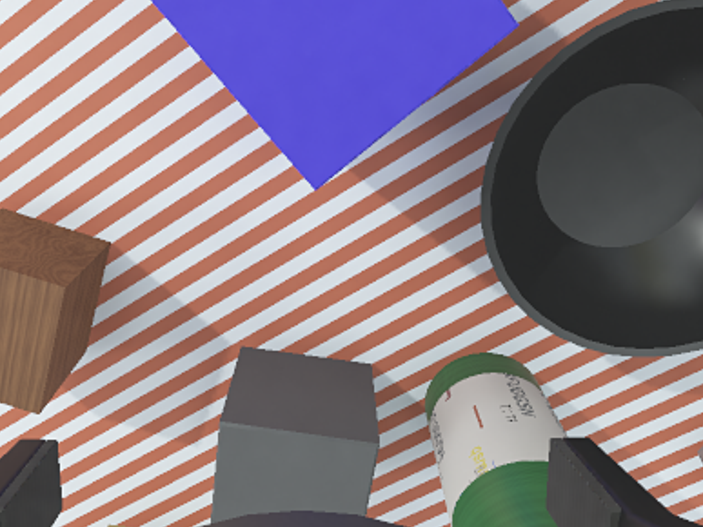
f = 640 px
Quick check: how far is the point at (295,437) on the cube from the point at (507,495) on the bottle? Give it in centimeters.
As the crow flies, the point at (295,437) on the cube to the point at (507,495) on the bottle is 6.5 cm.
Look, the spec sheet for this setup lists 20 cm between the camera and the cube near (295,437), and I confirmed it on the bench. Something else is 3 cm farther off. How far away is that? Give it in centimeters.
It works out to 23 cm.
